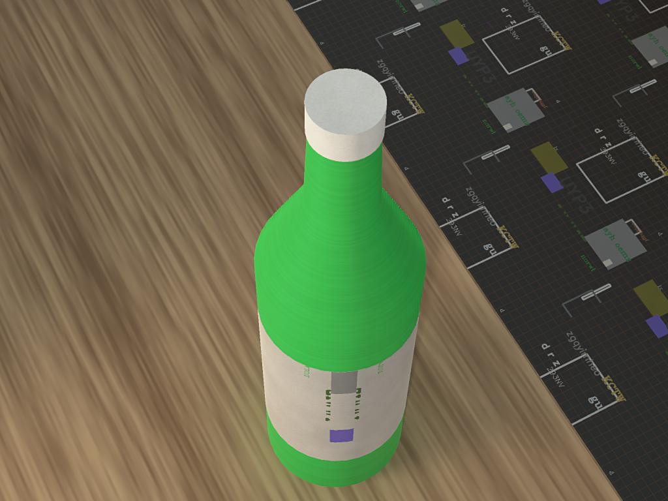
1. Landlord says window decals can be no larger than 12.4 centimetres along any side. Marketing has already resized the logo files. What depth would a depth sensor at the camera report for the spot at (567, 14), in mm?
1898mm
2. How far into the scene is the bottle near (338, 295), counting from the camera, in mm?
530mm
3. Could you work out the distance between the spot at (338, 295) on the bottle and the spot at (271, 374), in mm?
103mm
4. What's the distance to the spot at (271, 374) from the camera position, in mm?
619mm
